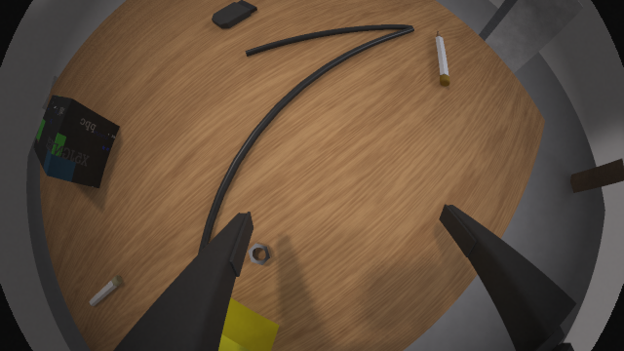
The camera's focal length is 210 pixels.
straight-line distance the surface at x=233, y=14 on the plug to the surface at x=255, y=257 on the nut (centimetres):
23.4
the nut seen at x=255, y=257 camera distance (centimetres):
12.1
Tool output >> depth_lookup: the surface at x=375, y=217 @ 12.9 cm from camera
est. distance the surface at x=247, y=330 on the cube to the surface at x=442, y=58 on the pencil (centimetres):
26.6
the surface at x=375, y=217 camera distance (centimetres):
12.9
